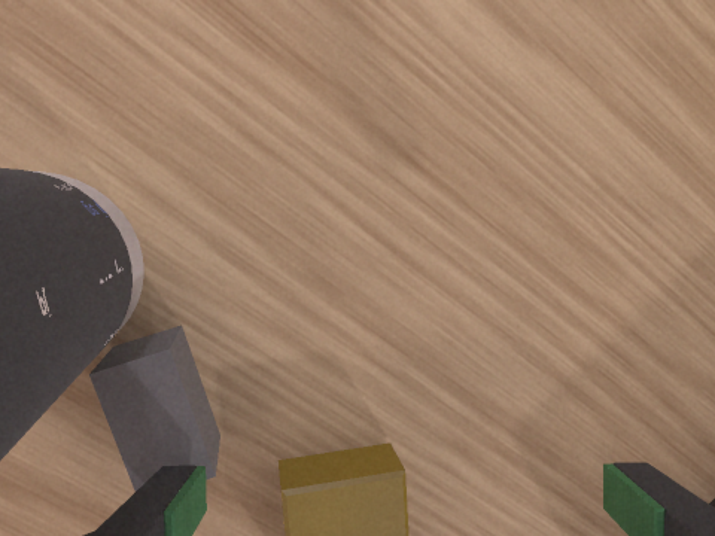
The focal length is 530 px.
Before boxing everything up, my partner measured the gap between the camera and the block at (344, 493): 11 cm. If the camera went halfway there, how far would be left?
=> 5.5 cm
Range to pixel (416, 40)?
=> 11.4 cm
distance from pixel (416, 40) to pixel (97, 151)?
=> 6.9 cm
